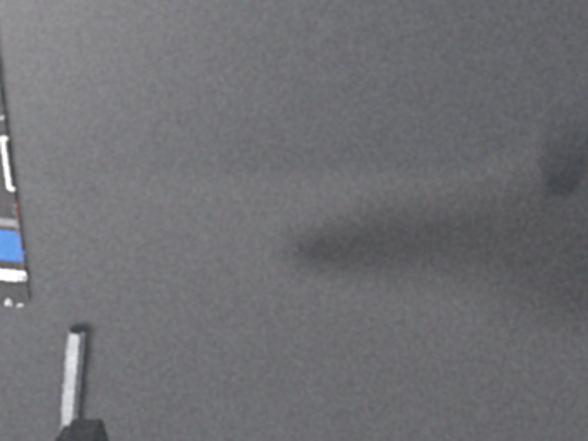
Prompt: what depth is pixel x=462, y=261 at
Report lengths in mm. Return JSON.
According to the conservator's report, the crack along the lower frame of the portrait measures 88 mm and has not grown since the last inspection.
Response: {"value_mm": 179}

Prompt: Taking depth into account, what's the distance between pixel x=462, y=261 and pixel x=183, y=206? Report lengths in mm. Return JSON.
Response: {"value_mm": 67}

